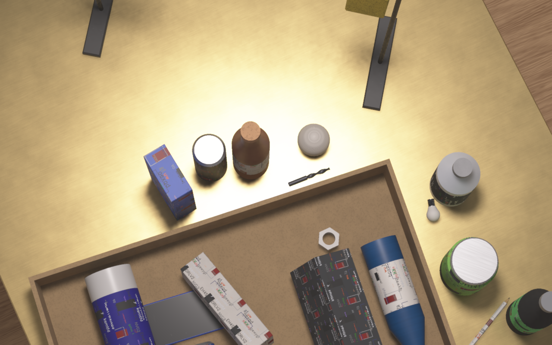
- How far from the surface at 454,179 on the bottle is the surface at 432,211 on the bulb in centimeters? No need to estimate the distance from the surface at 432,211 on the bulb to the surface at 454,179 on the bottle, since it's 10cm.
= 10
